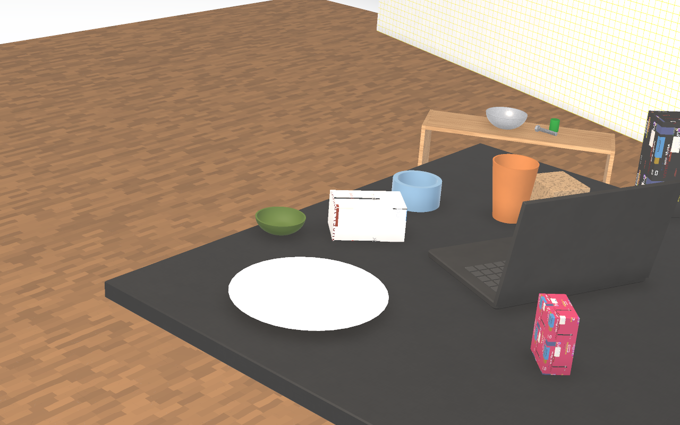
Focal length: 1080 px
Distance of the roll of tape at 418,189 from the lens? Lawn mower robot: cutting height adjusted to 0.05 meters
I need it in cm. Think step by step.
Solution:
True size ≈ 9.0 cm
Edge pixels: (392, 189), (440, 193)
Size in pixels = √((440 − 392)² + (193 − 189)²) = 48 px
Distance = focal length × true size / size in pixels = 1080 × 9.0 / 48 = 202.5 cm
